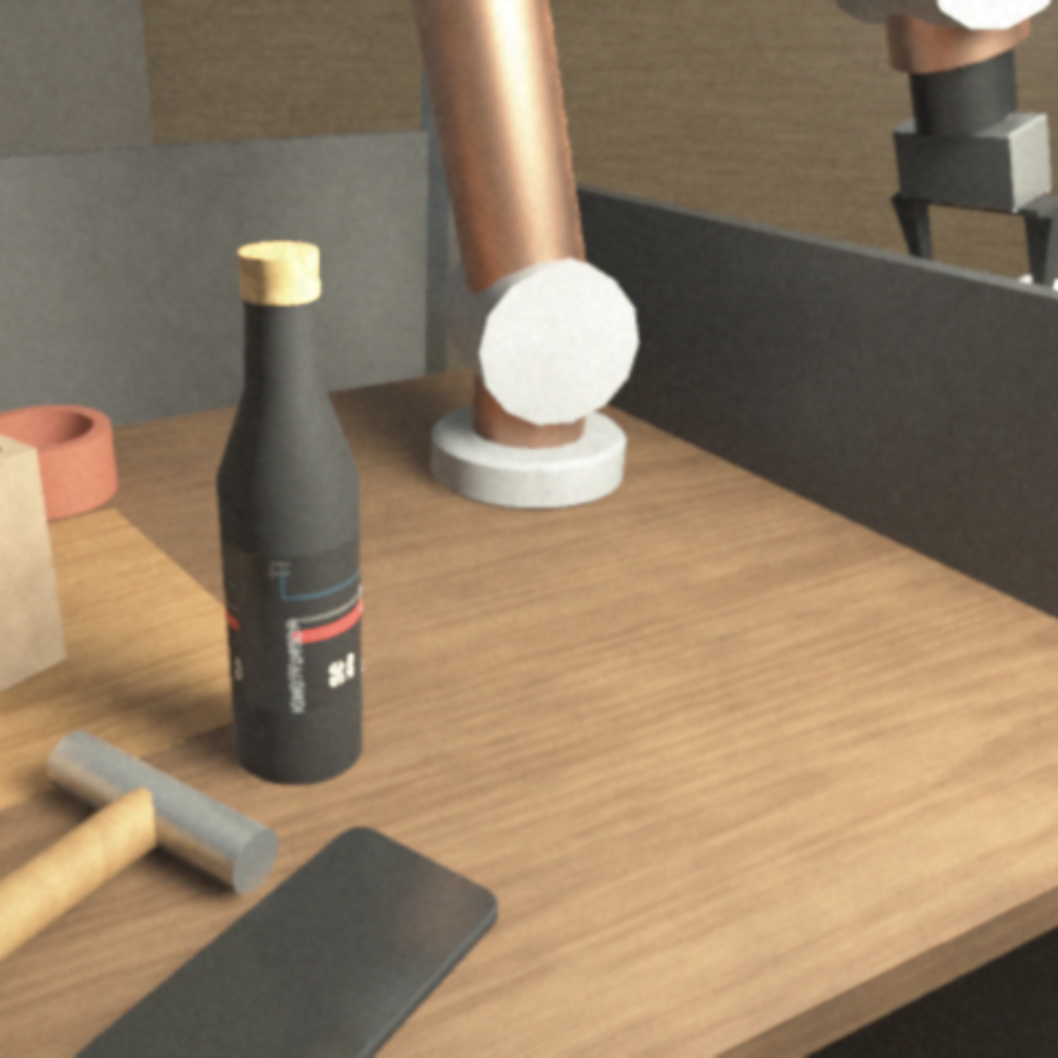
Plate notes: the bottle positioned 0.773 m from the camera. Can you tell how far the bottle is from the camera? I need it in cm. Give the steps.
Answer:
Depth ≈ 77.3 cm (your figure)
There's nothing to calculate: the depth is 77.3 cm.
